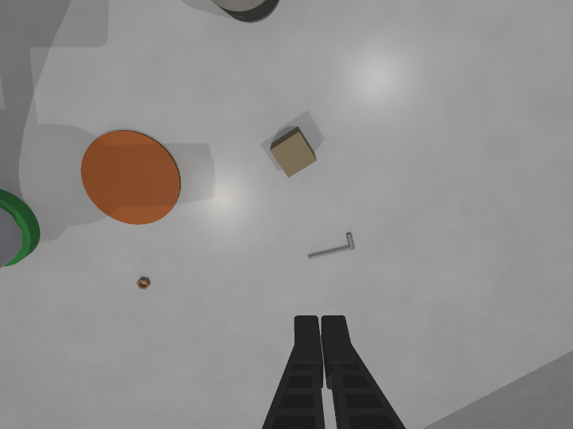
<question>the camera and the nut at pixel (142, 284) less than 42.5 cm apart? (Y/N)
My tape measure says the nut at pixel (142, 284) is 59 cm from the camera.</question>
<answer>N.</answer>
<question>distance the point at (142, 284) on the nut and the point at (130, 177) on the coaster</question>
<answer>Straight line: 17.9 cm.</answer>
